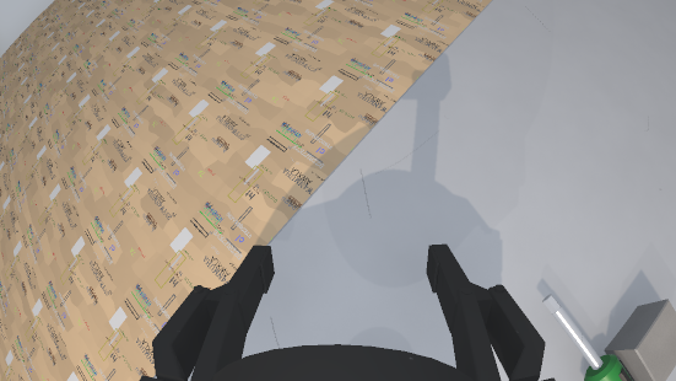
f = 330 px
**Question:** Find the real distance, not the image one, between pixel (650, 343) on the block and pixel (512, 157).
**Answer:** Around 155 millimetres, point to point.

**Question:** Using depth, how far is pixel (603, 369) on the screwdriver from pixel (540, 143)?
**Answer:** Close to 160 millimetres.

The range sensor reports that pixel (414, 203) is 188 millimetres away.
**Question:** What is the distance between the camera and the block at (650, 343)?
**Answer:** It's 106 millimetres away.

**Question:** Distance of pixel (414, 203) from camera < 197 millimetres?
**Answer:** yes

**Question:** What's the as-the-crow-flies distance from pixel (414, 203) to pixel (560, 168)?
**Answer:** I get 103 millimetres.

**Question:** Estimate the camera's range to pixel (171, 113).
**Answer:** That's 1131 millimetres.

